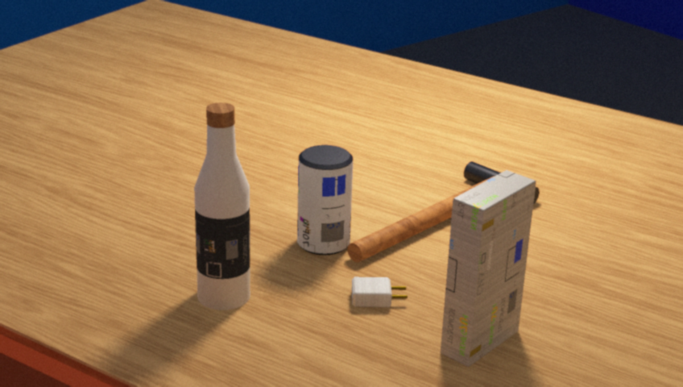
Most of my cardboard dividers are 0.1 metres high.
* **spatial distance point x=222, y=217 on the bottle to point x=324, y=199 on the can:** 0.171 metres
